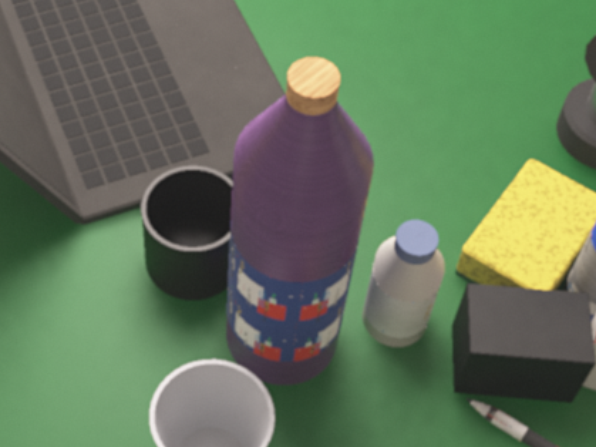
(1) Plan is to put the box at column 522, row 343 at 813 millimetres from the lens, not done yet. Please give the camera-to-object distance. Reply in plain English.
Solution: That's 878 millimetres.
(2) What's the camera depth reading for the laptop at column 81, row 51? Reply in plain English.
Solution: Its depth is about 1073 millimetres.
